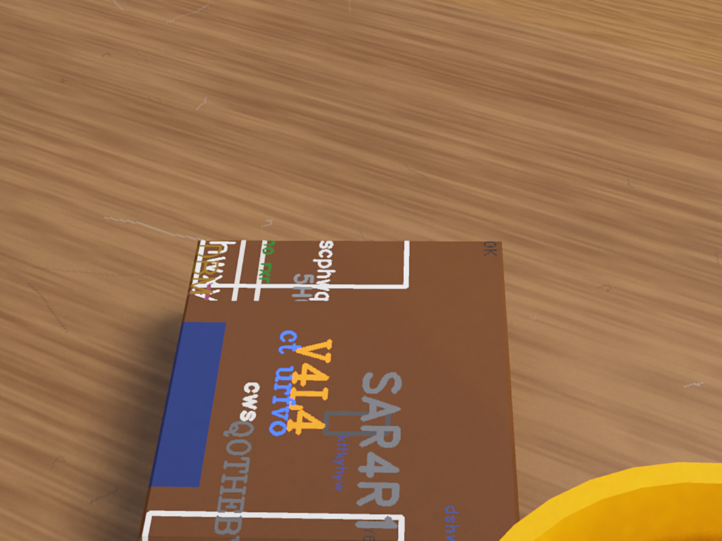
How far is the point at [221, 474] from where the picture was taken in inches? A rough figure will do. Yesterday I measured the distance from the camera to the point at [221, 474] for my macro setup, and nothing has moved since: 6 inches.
6 inches
